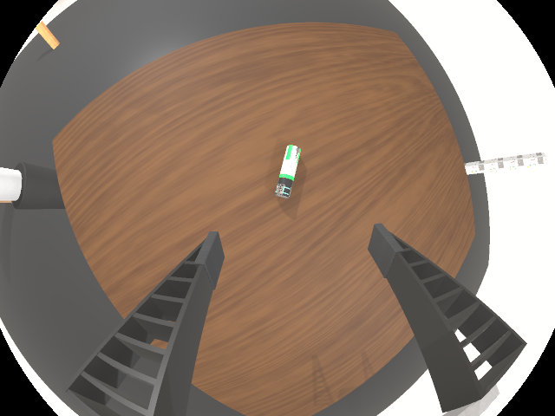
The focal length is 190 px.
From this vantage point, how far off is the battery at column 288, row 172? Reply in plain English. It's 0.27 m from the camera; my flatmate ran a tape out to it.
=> 0.27 m.
